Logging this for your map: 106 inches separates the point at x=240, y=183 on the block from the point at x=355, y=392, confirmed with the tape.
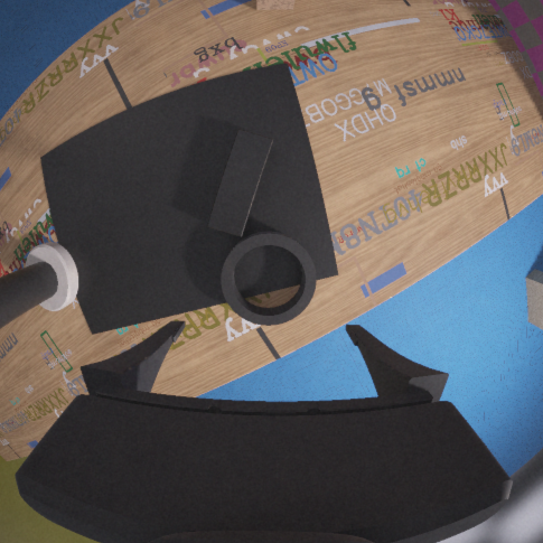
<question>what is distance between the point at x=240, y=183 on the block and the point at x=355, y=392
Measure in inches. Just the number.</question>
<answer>106</answer>
